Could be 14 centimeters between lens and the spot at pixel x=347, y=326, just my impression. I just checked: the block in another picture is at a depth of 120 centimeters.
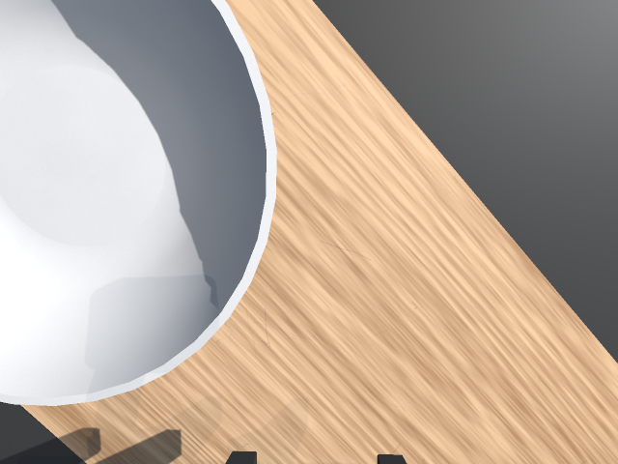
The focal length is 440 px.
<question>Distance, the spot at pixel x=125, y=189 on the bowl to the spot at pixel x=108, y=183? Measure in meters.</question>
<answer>approximately 0.007 m</answer>
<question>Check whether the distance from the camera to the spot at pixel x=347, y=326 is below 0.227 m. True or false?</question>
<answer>true</answer>
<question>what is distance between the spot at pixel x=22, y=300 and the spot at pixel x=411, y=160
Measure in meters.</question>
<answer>approximately 0.156 m</answer>
